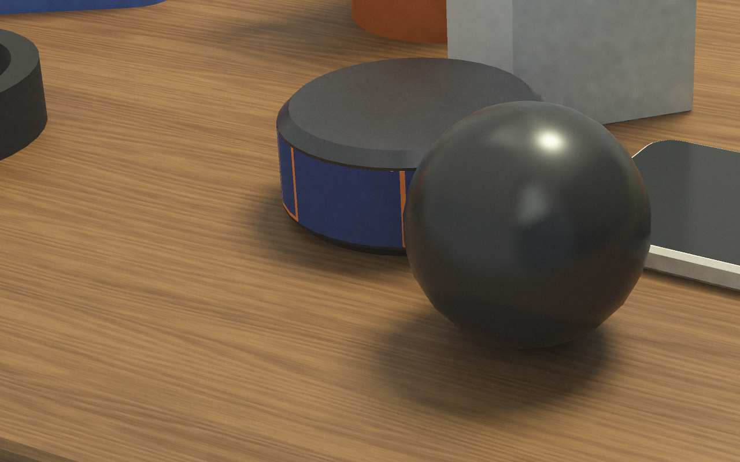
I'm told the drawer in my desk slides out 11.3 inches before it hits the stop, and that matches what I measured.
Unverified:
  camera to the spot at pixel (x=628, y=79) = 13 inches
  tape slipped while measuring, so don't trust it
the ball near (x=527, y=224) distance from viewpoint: 17.9 inches
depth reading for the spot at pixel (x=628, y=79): 24.6 inches
